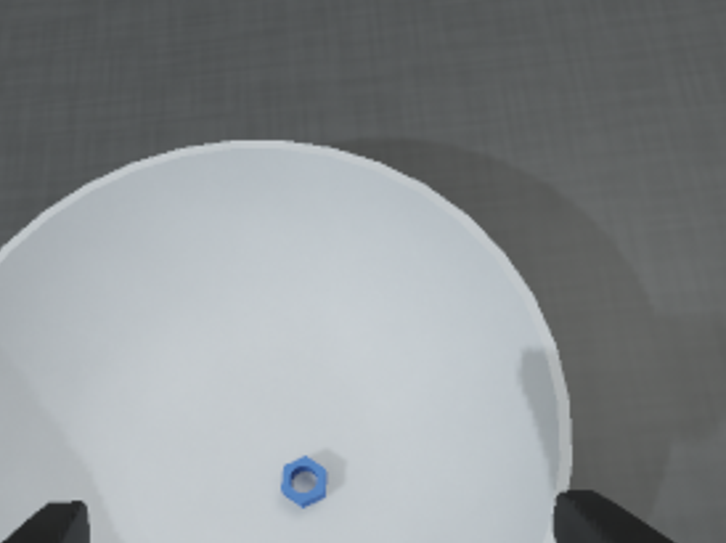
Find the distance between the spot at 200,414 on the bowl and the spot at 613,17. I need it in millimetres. Estimated: 215 mm.
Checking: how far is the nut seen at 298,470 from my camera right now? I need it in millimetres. The nut seen at 298,470 sits about 258 mm away.
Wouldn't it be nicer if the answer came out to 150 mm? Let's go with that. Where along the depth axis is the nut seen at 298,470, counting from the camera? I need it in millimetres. It's 258 mm away.
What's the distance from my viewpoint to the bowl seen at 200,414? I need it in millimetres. About 272 mm.
